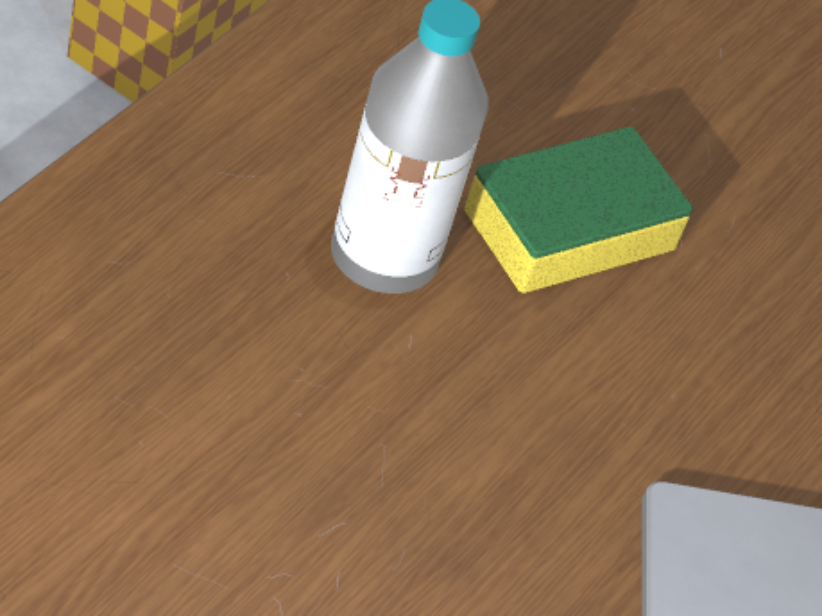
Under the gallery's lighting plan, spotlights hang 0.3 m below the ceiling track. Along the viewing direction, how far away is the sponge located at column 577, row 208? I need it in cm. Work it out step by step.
True span ≈ 11.8 cm
Edge pixels: (483, 234), (672, 180)
Span in the image = √((672 − 483)² + (234 − 180)²) = 197 px
Focal length ≈ 2300 px
Depth = focal length × true span ÷ span in the image = 2300 × 11.8 ÷ 197 = 137.8 cm
